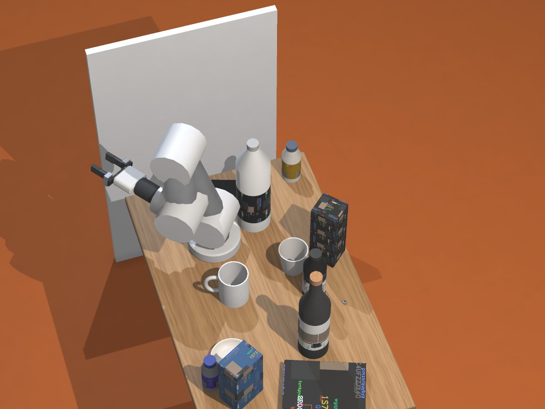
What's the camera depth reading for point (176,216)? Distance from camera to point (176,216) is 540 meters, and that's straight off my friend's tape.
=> That 540 meters doesn't fit this picture. I'd estimate 3.57 meters.
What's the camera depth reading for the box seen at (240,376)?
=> Looks like 3.4 meters.
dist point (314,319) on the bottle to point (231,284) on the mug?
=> My estimate is 0.34 meters.
